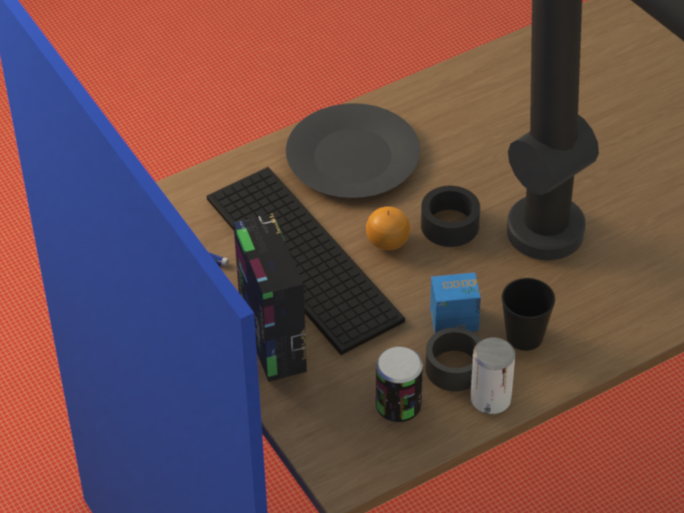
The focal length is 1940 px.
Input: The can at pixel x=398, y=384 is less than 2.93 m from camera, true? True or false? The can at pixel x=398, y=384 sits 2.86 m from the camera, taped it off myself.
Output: True.
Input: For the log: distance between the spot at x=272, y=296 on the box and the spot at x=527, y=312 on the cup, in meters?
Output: Roughly 0.44 m.
